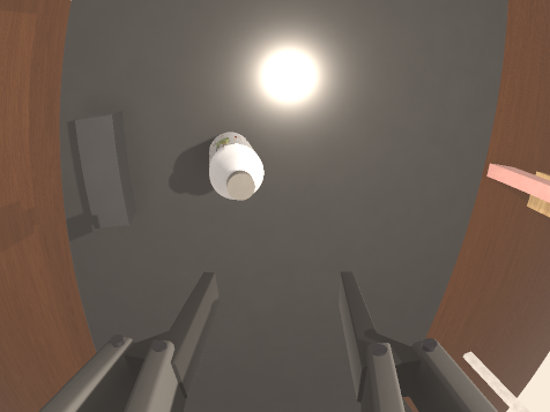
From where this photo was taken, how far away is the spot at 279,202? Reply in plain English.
The spot at 279,202 sits 54.5 cm from the camera.
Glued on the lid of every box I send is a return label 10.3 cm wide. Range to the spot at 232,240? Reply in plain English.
Measured from the camera, the spot at 232,240 is 55.3 cm away.
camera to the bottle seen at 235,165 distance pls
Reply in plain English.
The distance from the camera to the bottle seen at 235,165 is 35.4 cm.
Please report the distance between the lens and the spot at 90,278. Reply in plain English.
The spot at 90,278 has a depth from the camera of 52.3 cm.
